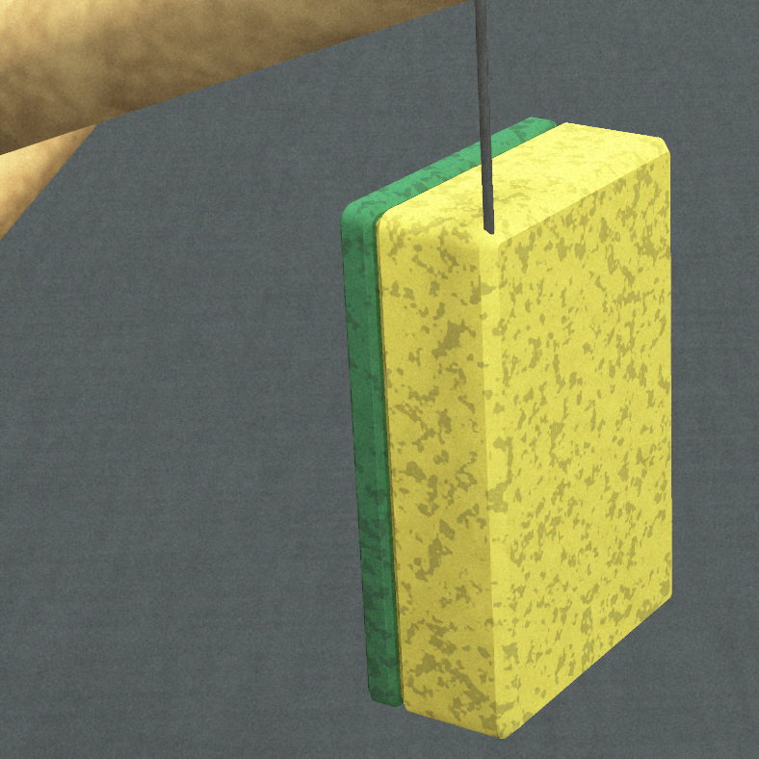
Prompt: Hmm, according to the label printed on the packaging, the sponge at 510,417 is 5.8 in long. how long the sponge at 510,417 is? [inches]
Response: It's 5.8 in long.

